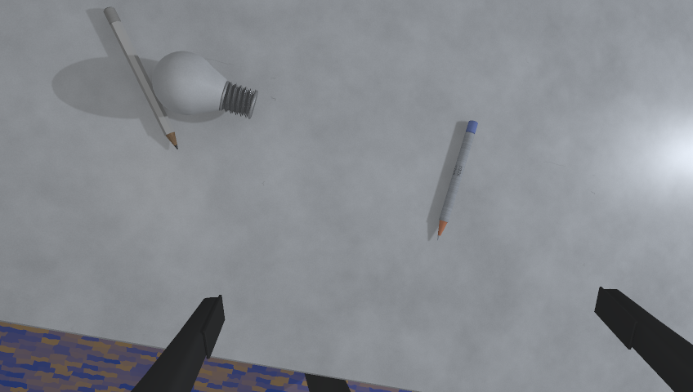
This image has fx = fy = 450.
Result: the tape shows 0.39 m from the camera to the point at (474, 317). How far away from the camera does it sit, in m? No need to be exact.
0.39 m.

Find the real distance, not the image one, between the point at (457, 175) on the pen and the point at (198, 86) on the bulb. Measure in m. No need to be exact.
0.21 m.

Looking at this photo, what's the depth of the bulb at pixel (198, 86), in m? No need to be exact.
0.3 m.

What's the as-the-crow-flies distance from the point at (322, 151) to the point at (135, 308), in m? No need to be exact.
0.18 m.

